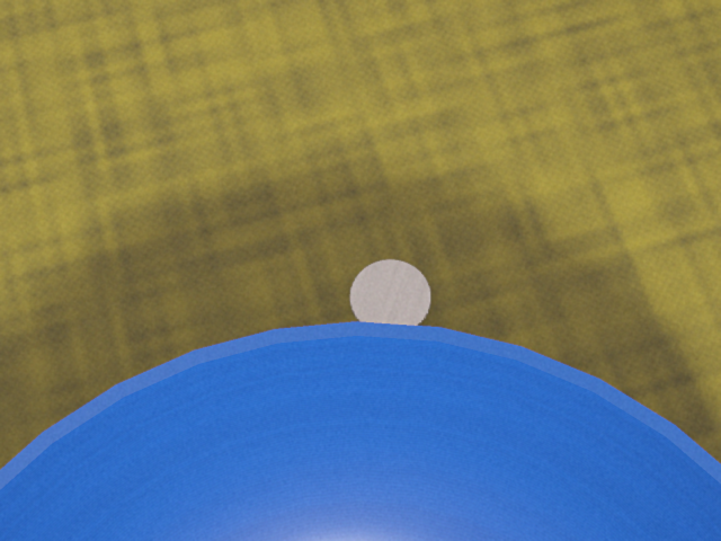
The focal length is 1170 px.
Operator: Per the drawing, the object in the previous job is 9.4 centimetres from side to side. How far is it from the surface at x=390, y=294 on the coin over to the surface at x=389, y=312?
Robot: Looks like 0.5 centimetres.
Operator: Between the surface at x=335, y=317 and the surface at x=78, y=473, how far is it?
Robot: My estimate is 8.7 centimetres.
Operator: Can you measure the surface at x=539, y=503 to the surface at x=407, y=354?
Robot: I'd say 4.7 centimetres.
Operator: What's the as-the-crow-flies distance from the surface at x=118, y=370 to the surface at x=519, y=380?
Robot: It comes to 11 centimetres.
